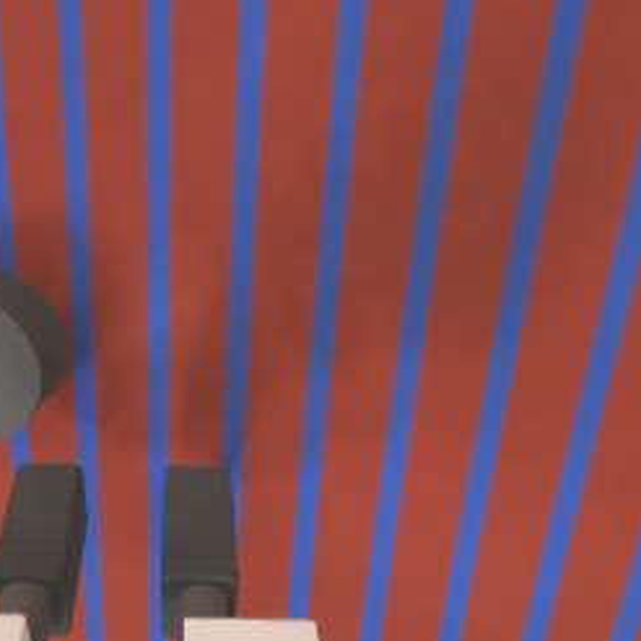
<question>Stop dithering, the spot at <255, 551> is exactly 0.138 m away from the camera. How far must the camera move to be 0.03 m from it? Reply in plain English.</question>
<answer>That would be 0.108 m.</answer>
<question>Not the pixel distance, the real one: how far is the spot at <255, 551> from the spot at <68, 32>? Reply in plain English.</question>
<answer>0.101 m</answer>
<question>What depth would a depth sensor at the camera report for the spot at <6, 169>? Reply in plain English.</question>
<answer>That's 0.115 m.</answer>
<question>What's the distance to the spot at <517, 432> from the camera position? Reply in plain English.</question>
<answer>0.129 m.</answer>
